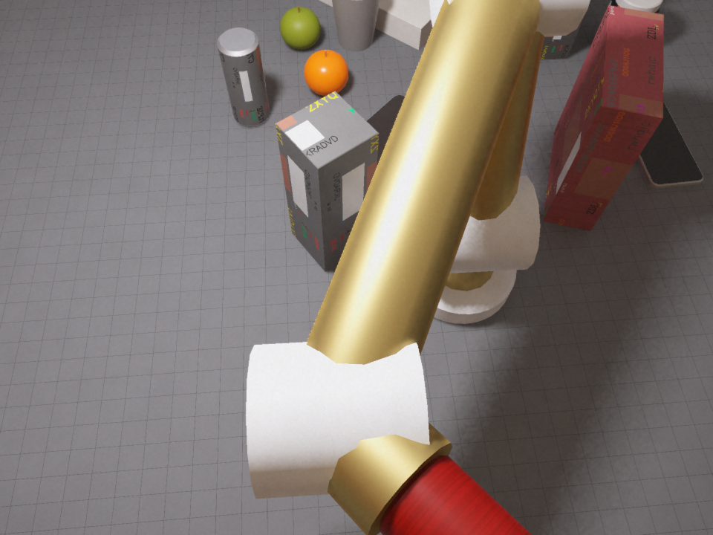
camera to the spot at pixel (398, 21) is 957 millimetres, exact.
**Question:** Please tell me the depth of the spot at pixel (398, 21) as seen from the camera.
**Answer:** It's 957 millimetres away.

